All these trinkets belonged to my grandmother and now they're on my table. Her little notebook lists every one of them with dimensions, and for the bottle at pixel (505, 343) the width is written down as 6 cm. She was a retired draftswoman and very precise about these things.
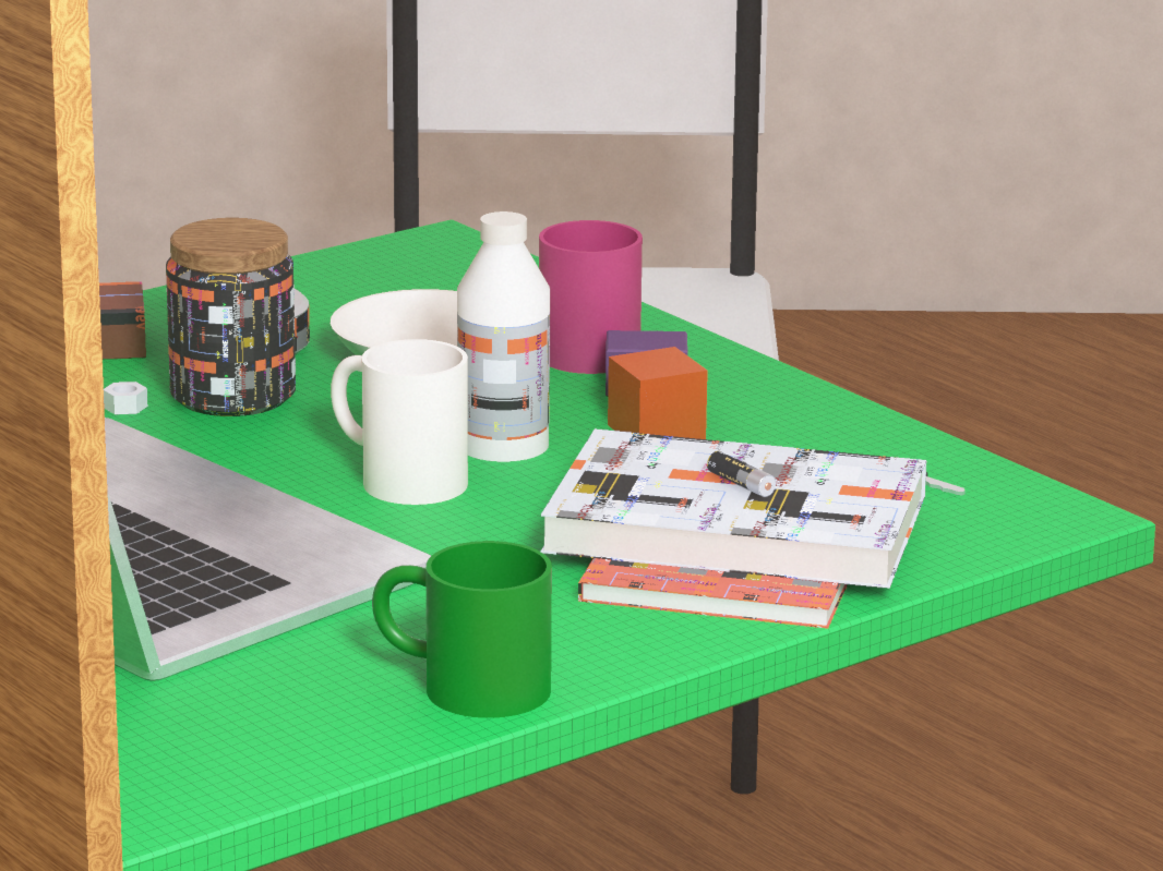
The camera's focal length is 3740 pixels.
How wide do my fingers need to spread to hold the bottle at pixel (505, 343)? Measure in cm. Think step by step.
Real size = 6.0 cm (given)
Answer: 6.0 cm
